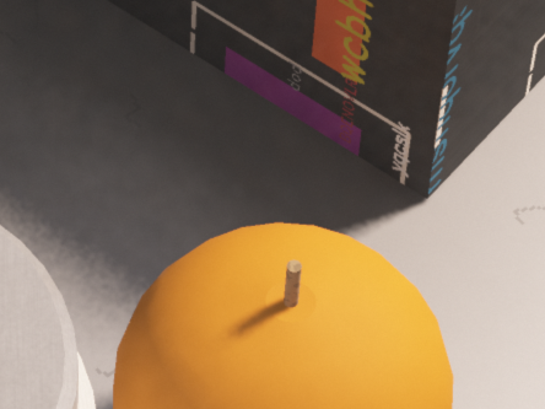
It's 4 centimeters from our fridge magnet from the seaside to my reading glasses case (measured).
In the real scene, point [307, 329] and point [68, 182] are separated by 10 centimeters, point to point.
